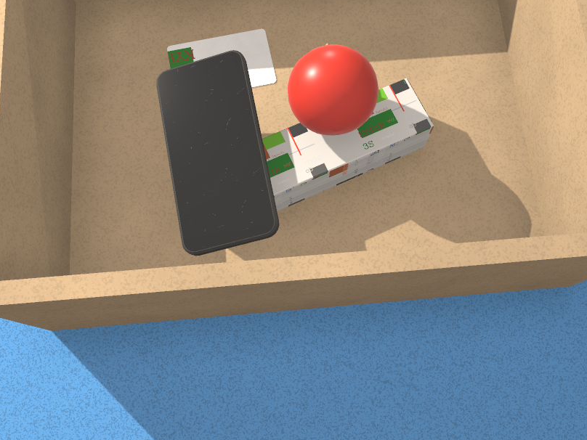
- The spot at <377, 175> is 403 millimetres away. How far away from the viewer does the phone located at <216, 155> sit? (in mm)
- 359 millimetres.
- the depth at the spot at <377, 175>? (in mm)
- 403 millimetres.
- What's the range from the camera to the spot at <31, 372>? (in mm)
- 373 millimetres.
